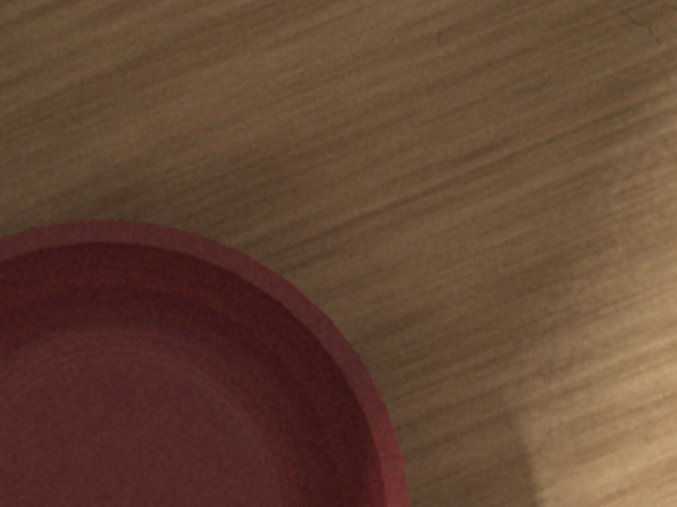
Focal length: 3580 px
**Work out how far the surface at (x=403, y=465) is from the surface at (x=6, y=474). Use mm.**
It comes to 59 millimetres.

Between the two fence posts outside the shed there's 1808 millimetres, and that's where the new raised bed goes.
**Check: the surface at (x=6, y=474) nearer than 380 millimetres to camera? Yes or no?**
no

